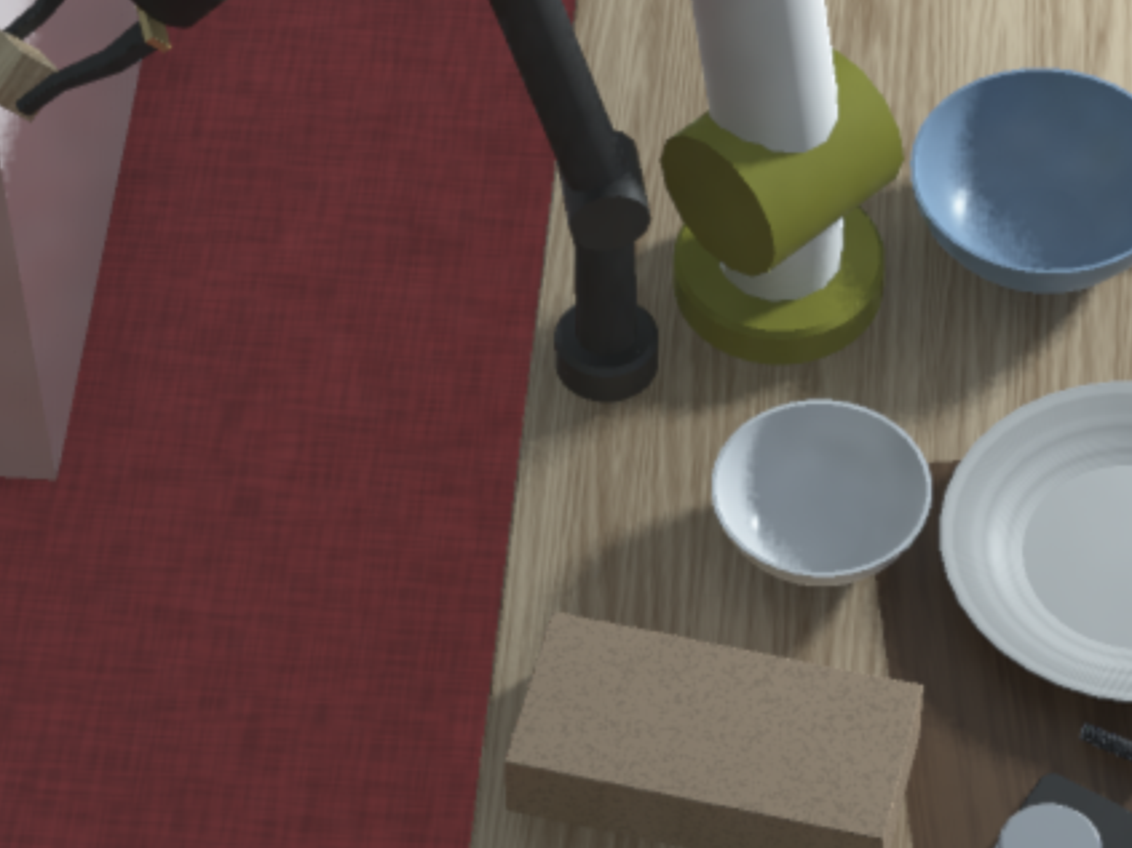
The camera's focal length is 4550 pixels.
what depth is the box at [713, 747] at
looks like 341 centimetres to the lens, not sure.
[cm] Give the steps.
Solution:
Physical size ≈ 23.7 cm
Edges: (523, 708), (906, 788)
Apparent size = √((906 − 523)² + (788 − 708)²) = 391 px
Depth = focal length × physical size / apparent size = 4550 × 23.7 / 391 = 275.8 cm
